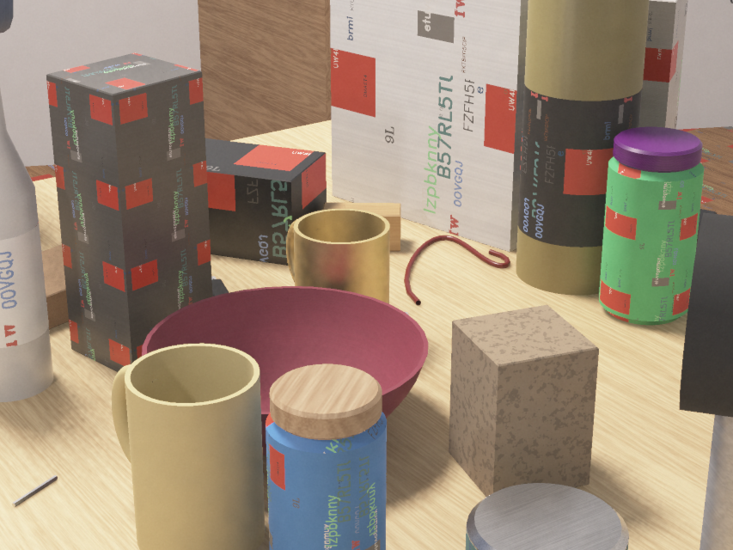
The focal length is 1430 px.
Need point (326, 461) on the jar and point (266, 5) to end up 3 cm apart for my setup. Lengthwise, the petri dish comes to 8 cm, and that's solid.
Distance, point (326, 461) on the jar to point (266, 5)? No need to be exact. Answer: 263 cm
